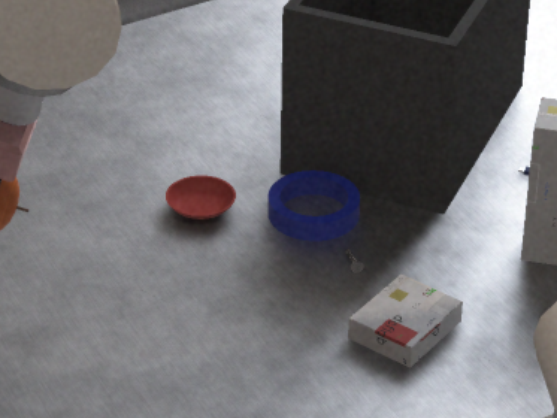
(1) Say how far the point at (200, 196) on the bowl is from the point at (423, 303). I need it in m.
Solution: approx. 0.33 metres
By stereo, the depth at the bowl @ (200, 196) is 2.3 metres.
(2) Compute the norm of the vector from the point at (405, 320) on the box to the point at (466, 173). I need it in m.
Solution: approx. 0.32 metres
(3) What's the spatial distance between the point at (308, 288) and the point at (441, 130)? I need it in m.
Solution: approx. 0.23 metres
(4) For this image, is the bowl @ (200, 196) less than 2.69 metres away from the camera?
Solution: yes
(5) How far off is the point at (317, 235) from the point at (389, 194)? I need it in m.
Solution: approx. 0.12 metres
